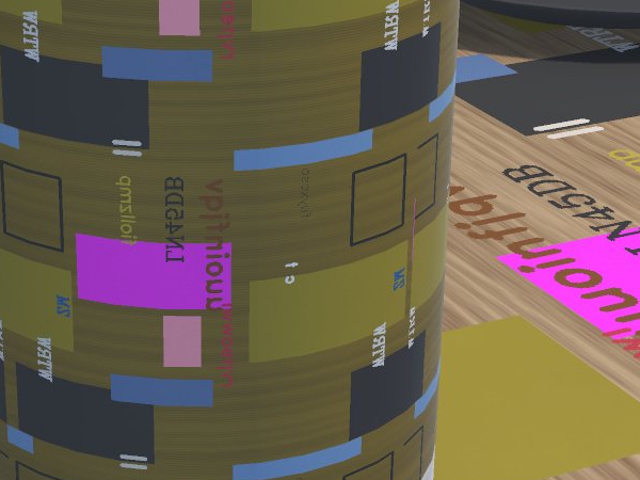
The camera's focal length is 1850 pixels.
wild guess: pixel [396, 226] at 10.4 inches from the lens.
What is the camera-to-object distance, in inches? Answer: about 11.7 inches
